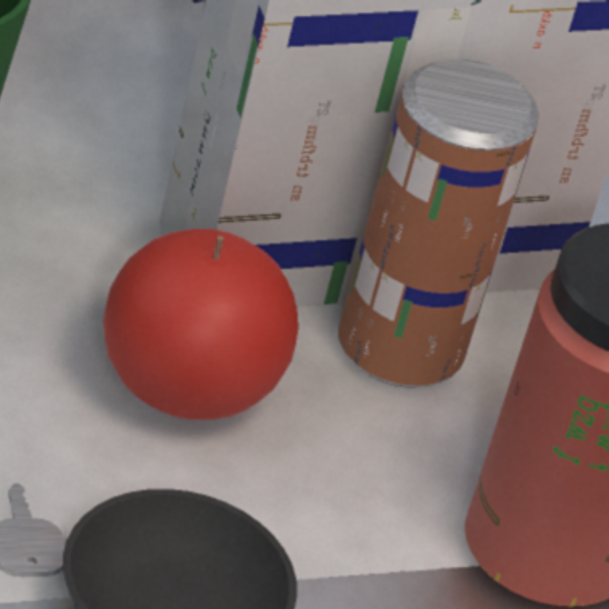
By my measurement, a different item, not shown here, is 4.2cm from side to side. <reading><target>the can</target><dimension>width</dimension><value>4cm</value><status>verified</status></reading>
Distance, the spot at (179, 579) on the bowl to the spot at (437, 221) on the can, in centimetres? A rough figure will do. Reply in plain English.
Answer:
It comes to 14cm.
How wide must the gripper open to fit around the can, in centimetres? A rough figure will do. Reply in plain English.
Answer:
4cm wide.
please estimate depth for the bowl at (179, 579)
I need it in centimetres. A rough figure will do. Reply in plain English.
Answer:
That's 97cm.
